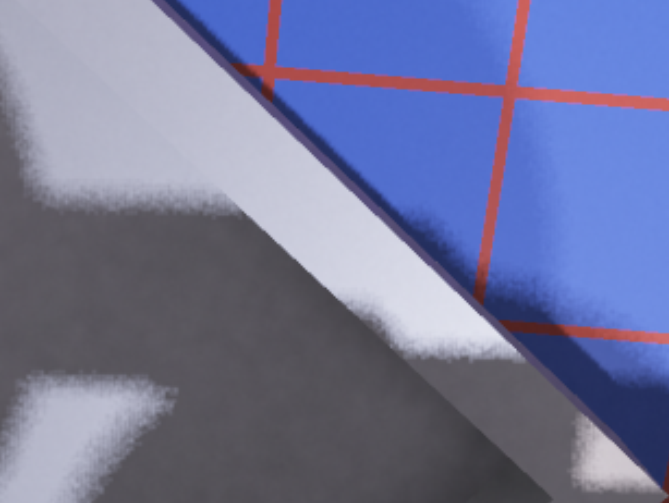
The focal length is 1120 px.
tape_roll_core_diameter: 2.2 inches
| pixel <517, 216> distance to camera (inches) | 4.3 |
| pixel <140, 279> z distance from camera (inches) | 4.1 |
